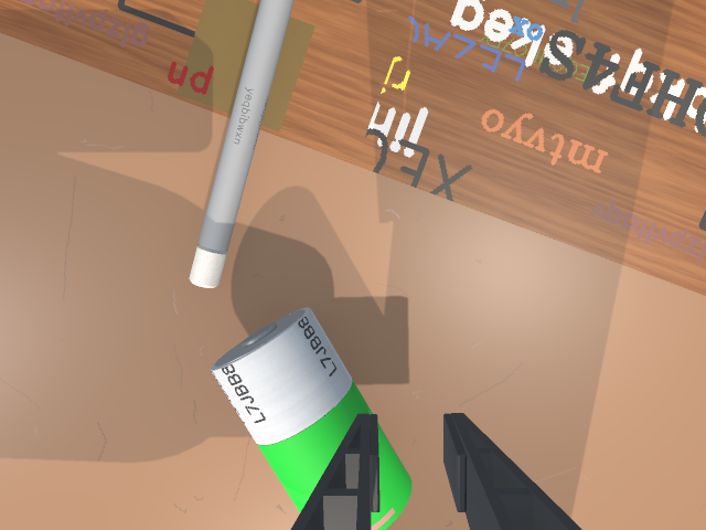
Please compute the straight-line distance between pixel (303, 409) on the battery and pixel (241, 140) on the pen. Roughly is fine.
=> 8 centimeters
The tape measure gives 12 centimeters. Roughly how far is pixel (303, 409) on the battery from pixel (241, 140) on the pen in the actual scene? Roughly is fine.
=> 12 centimeters
